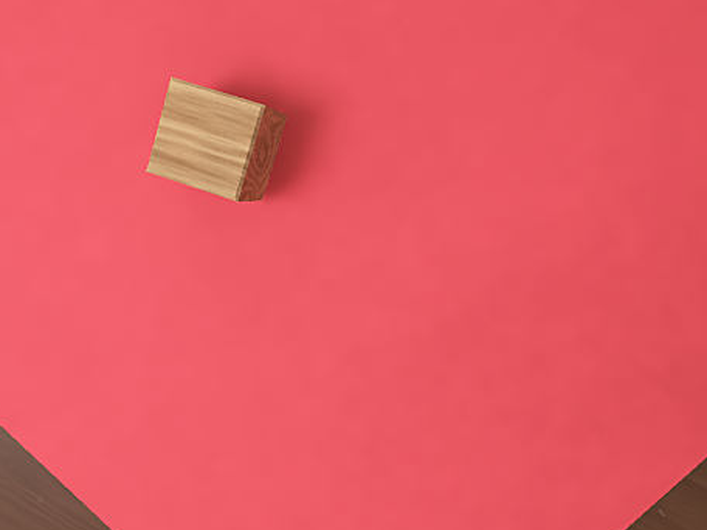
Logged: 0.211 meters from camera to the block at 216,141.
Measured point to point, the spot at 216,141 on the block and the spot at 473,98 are 0.087 meters apart.
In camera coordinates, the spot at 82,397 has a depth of 0.263 meters.
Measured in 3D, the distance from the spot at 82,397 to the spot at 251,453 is 0.074 meters.
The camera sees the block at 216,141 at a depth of 0.211 meters.
